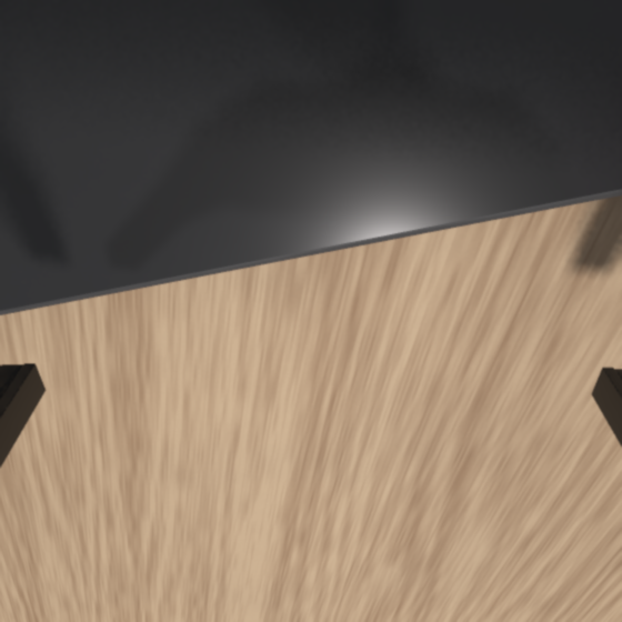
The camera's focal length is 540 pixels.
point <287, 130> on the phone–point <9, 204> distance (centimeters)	5.8
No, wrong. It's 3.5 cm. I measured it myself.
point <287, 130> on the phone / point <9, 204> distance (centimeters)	3.5
